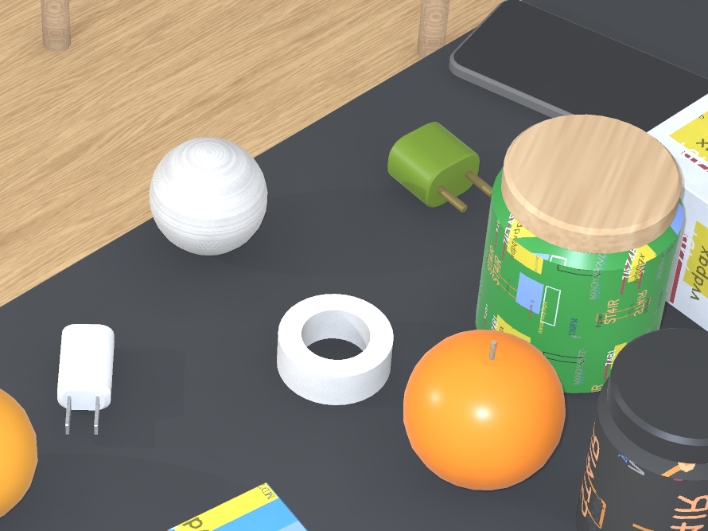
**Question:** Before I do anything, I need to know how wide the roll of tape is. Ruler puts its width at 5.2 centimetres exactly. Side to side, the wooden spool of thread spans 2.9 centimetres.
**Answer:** 5.2 centimetres

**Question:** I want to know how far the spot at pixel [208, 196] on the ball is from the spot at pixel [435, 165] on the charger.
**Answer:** 12.3 centimetres

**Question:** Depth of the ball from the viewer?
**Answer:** 107.2 centimetres

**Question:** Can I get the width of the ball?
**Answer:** 5.5 centimetres

